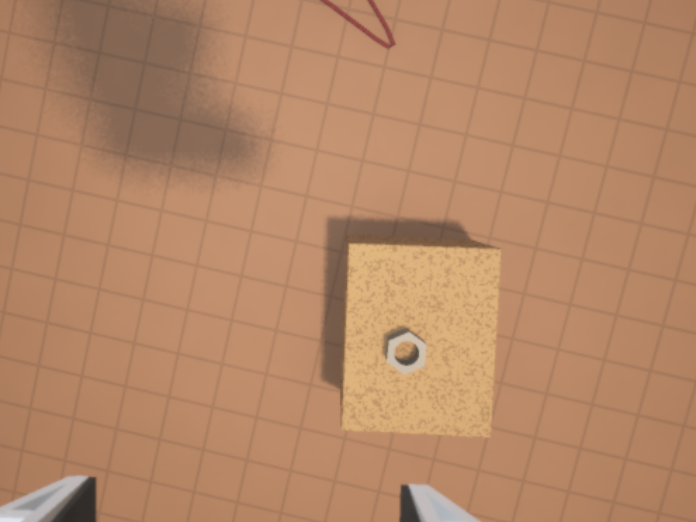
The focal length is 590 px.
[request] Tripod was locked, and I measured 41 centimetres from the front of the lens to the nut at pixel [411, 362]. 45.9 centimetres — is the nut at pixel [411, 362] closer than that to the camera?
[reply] Yes
